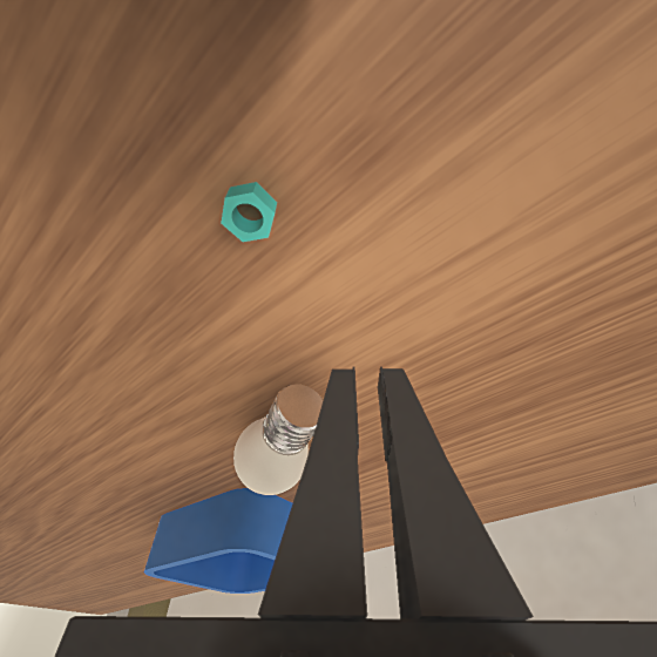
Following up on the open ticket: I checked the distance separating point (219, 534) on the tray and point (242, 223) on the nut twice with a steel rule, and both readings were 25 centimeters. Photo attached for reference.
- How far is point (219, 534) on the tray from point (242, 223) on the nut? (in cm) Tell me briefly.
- 25 cm
